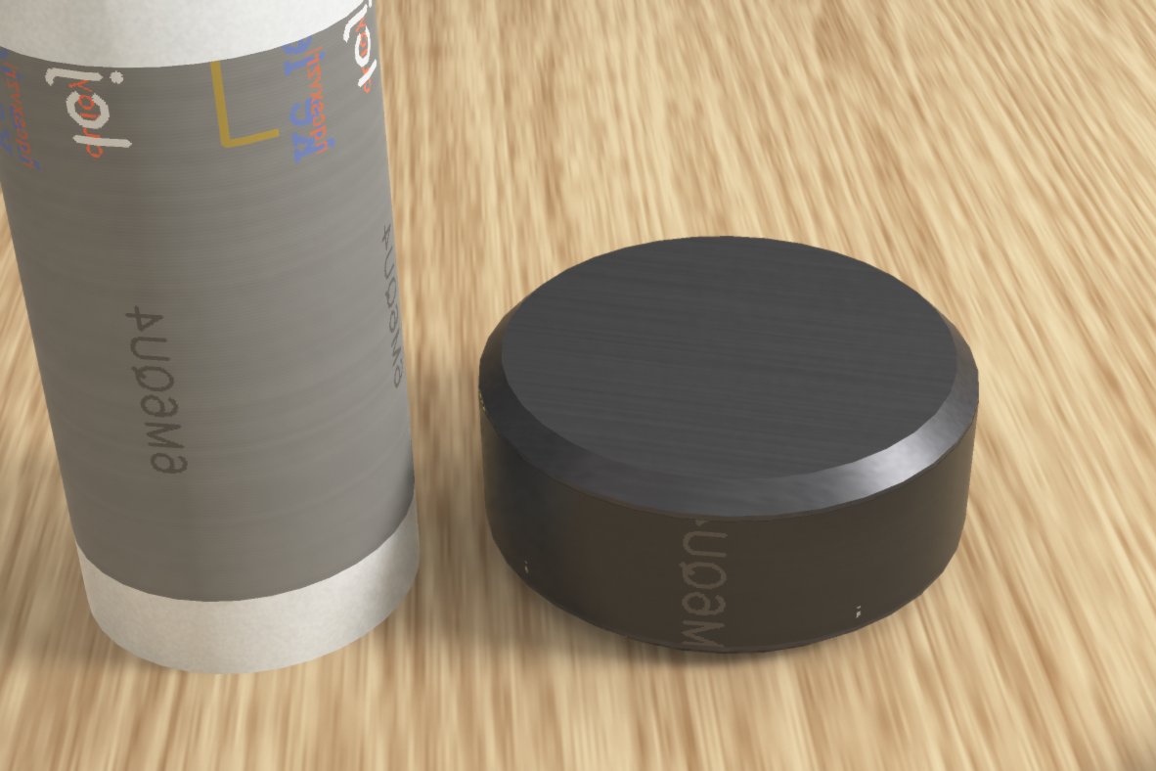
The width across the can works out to 81 millimetres.
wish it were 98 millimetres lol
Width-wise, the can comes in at 81 millimetres.
